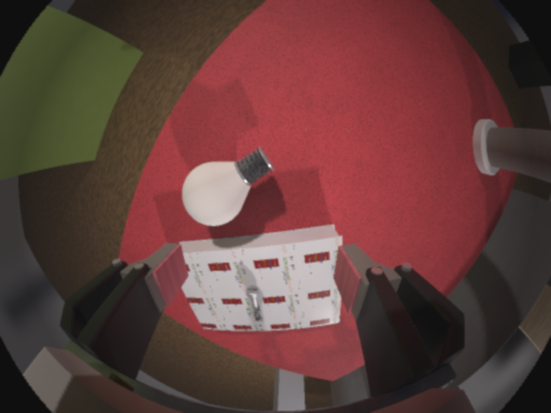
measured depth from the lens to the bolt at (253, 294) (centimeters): 17.9
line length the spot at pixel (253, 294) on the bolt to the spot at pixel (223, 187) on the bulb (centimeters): 11.2
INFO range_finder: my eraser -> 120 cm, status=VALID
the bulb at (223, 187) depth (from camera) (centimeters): 14.5
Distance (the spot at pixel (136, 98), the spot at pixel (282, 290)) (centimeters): 136.8
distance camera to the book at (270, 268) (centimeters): 18.6
